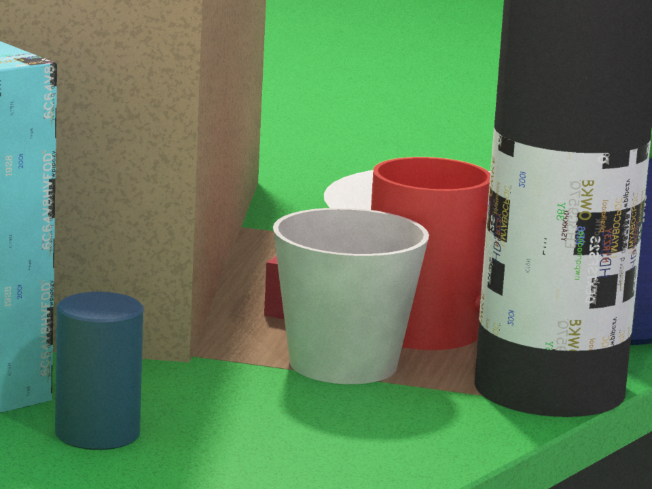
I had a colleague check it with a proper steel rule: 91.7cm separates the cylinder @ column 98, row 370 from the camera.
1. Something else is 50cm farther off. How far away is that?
141.7cm
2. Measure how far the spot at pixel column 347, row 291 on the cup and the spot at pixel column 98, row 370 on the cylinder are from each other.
12.9cm
